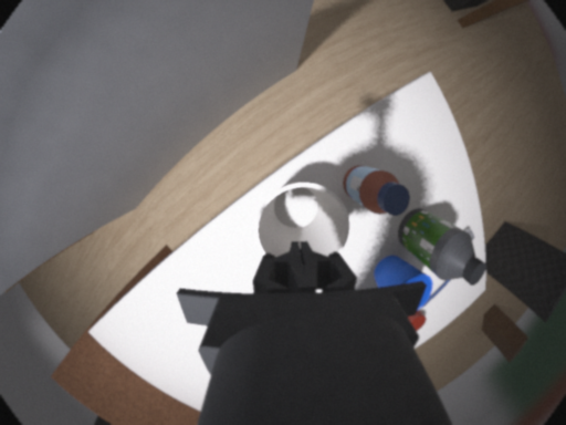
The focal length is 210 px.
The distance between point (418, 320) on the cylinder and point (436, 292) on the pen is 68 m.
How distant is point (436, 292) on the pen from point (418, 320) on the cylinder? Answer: I think there's been a mix-up: it looks like 68 millimetres, not 68 m.
